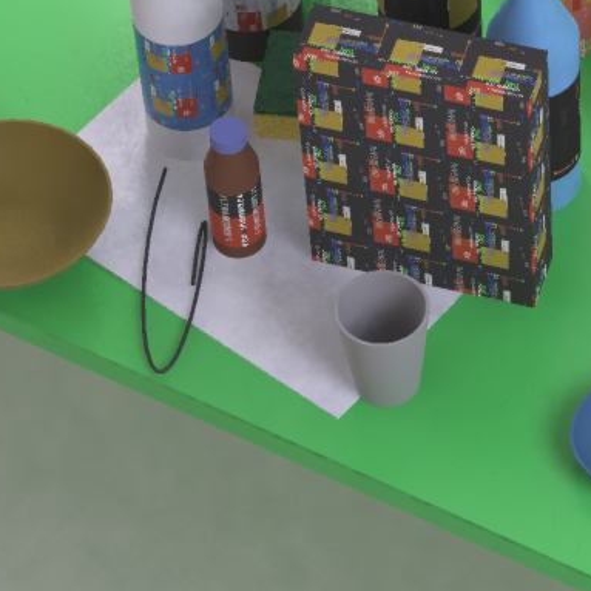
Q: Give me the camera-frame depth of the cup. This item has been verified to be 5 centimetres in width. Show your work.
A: Actual span = 5.0 cm (your figure)
Opposite edges: (344, 349), (427, 325)
Apparent span = √((427 − 344)² + (349 − 325)²) = 86 px
Focal length ≈ 4320 px
Distance = focal length × actual span ÷ apparent span = 4320 × 5.0 ÷ 86 = 251.2 cm
